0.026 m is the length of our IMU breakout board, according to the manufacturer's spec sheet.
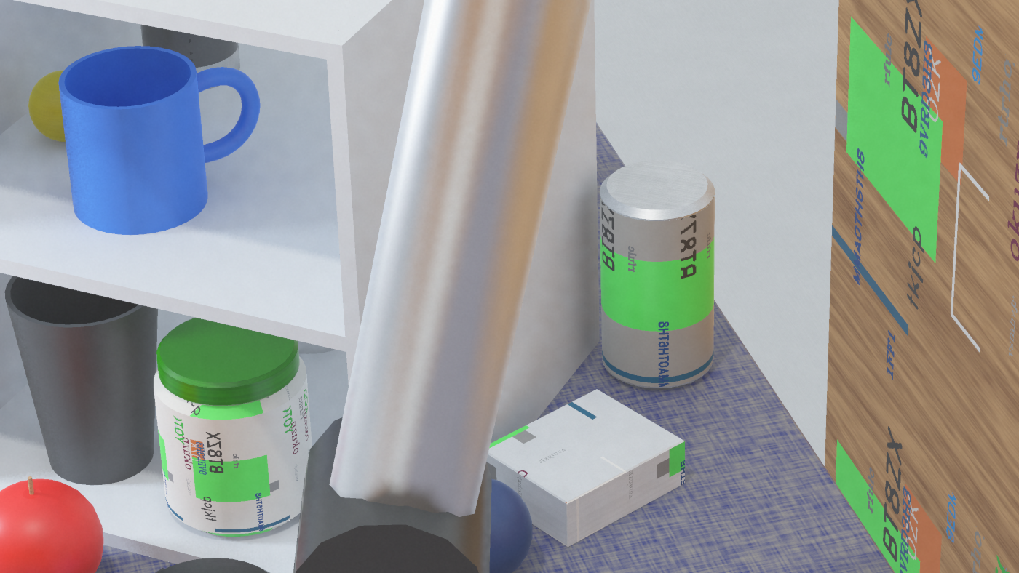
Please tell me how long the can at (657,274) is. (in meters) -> 0.13 m.
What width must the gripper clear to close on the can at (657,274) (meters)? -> 0.07 m.
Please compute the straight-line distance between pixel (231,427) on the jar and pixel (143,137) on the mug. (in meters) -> 0.16 m.
